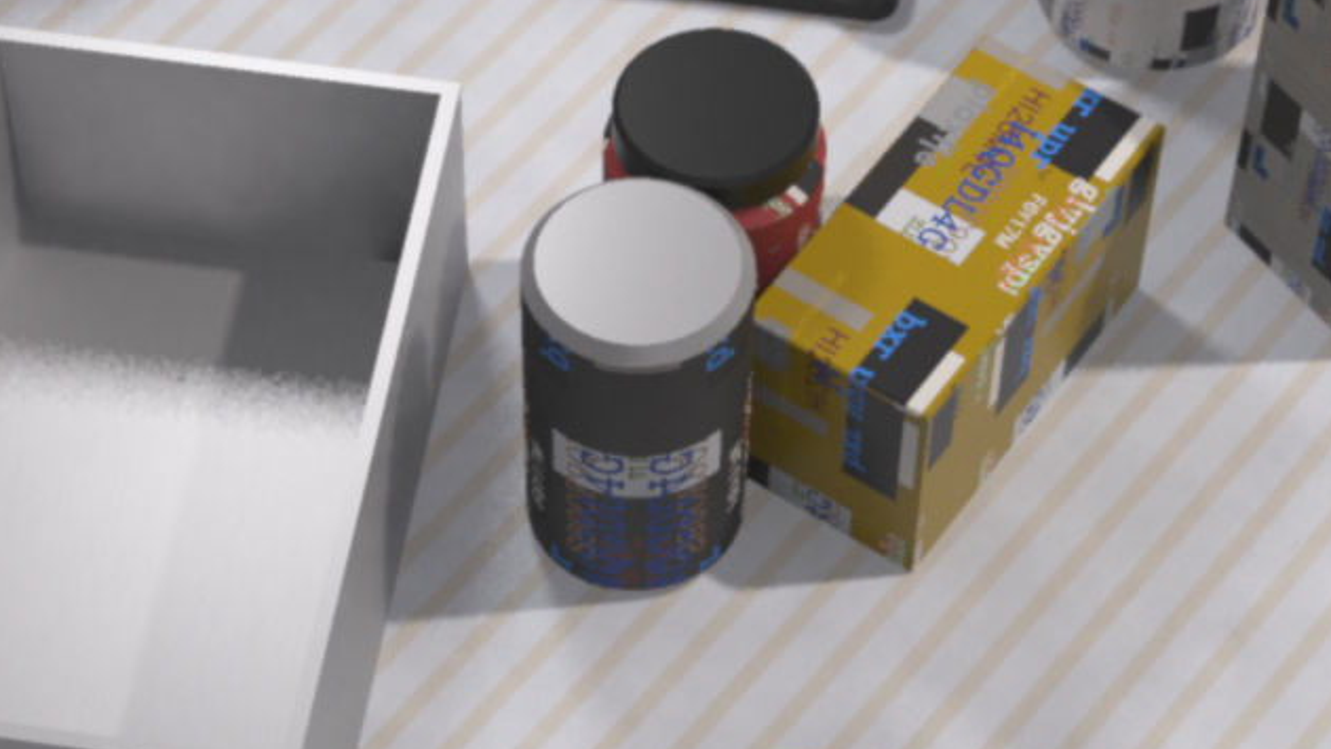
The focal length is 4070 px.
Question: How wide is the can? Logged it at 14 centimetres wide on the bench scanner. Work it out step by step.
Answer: Actual size ≈ 14.0 cm (your figure)
So the width is 14.0 cm.
